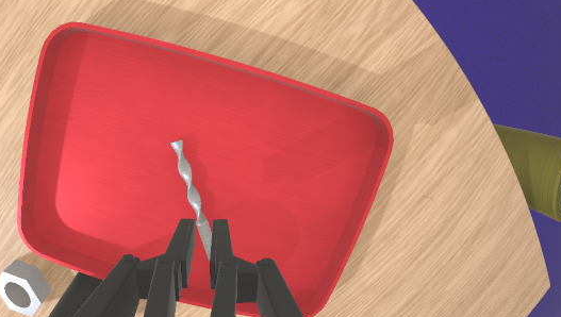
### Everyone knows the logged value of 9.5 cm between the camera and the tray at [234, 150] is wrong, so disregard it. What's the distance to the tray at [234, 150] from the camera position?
19.4 cm.

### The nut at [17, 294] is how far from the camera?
17.9 cm.

